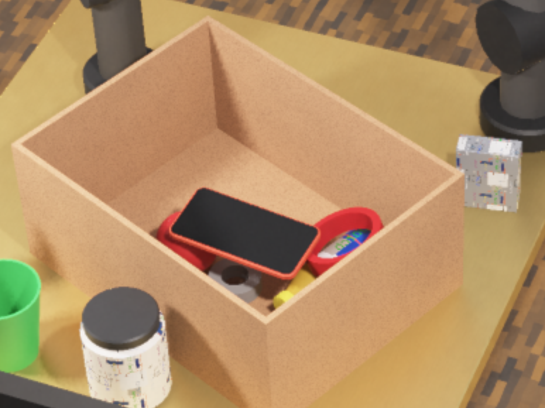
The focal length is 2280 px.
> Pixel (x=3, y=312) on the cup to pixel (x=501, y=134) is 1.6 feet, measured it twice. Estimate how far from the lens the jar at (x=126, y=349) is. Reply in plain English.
6 feet from the camera.
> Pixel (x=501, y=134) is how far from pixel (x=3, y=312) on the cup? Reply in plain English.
Straight line: 1.6 feet.
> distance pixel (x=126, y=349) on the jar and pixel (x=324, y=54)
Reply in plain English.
1.6 feet
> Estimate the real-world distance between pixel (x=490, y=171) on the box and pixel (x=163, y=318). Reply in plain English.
1.1 feet
